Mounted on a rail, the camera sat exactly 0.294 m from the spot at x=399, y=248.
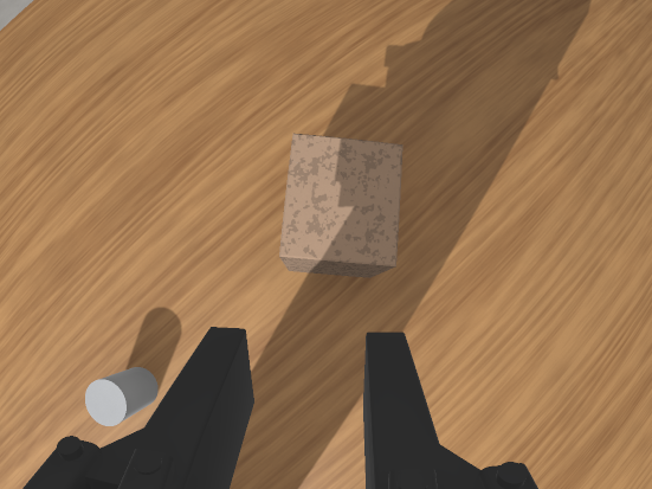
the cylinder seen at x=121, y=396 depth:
0.219 m
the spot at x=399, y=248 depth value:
0.294 m
